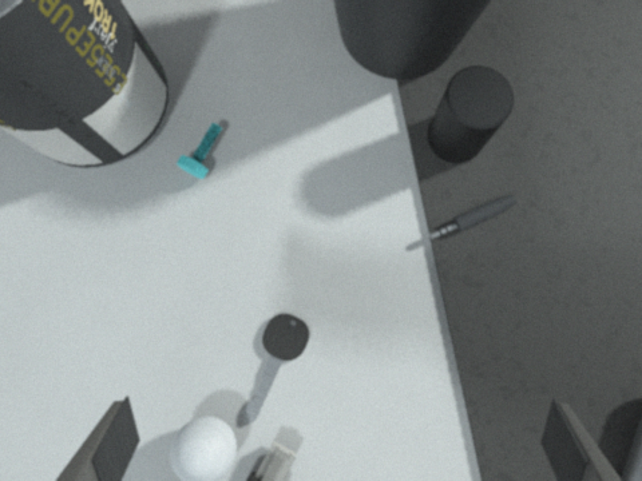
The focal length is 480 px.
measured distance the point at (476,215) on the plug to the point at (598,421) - 11 centimeters.
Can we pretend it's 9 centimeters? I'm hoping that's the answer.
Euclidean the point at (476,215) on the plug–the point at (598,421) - 11 centimeters.
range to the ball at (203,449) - 19 centimeters.
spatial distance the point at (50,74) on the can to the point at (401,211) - 15 centimeters.
